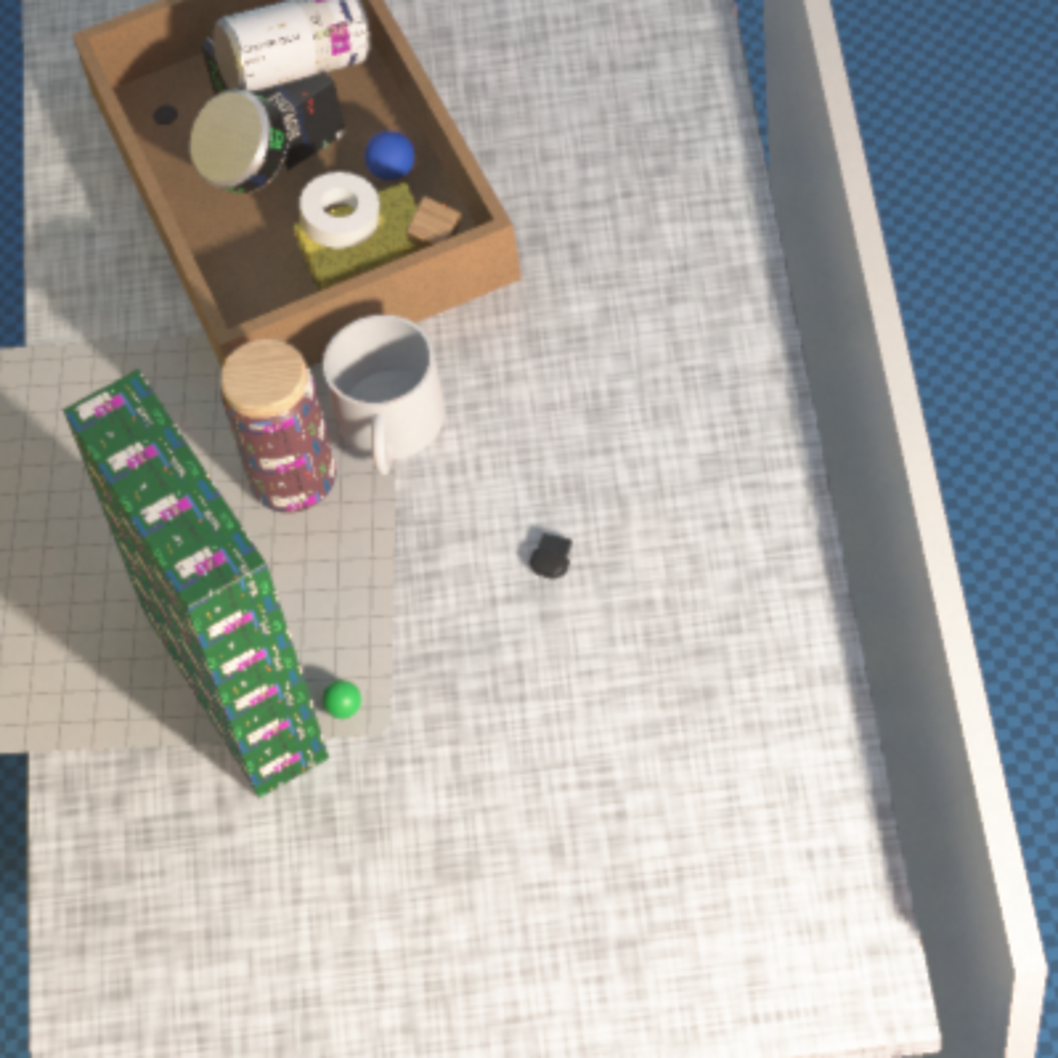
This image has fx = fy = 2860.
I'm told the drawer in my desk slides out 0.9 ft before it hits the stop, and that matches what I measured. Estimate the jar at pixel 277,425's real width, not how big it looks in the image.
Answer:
0.2 ft
